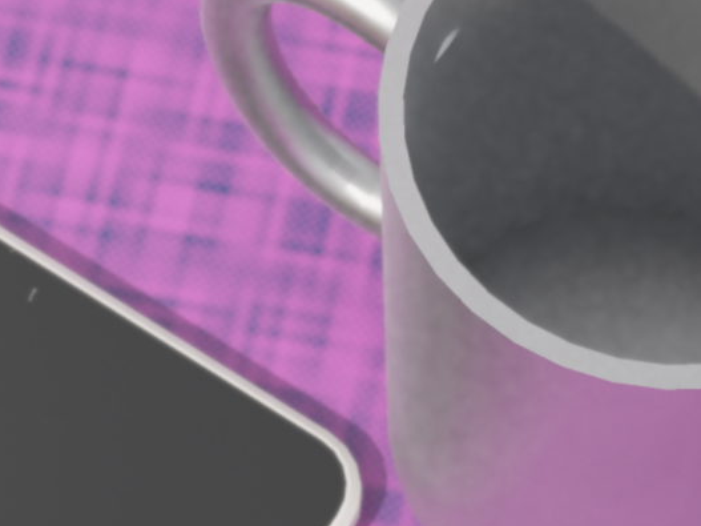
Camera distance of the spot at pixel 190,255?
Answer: Approximately 18.1 inches.
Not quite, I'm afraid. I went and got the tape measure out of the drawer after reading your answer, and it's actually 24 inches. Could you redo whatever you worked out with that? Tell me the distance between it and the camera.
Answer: Depth: 24 inches.
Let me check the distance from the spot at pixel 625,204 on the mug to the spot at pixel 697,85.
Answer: I get 2.4 inches.
